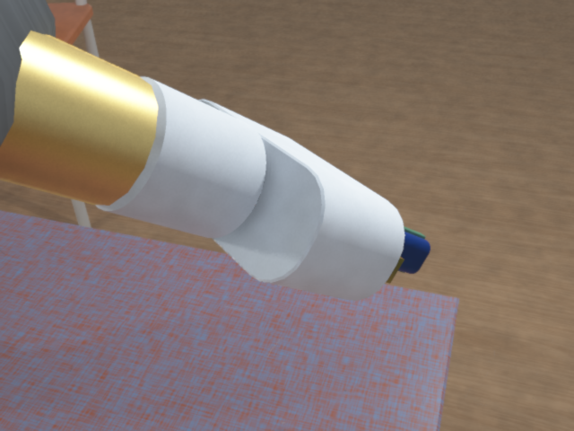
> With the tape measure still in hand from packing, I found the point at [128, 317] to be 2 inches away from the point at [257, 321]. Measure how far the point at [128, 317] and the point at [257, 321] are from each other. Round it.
2 inches.
